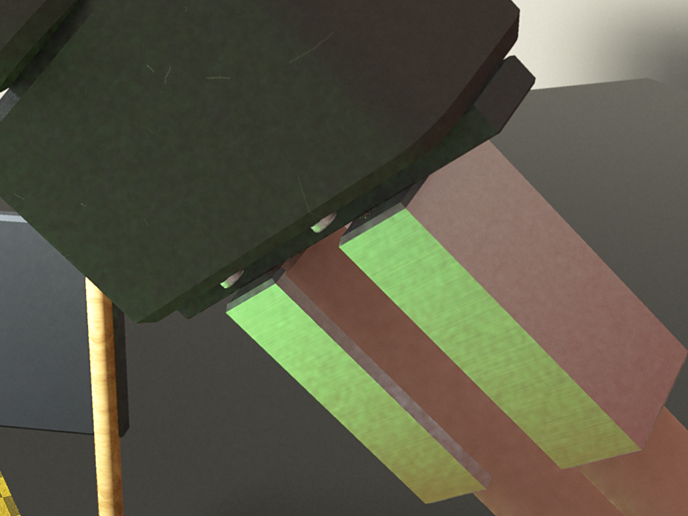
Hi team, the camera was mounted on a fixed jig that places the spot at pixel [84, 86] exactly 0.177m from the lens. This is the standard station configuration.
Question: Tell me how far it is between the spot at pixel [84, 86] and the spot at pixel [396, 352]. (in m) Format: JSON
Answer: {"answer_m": 0.064}

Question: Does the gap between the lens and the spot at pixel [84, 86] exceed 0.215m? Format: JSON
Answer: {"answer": false}

